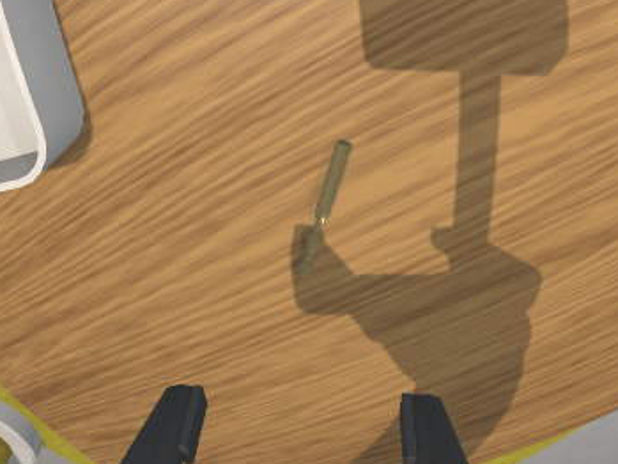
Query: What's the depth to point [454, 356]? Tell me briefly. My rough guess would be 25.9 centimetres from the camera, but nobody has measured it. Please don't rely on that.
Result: I'd say 29.1 centimetres.
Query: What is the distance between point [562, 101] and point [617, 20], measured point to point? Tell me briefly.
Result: Roughly 4.5 centimetres in a straight line.
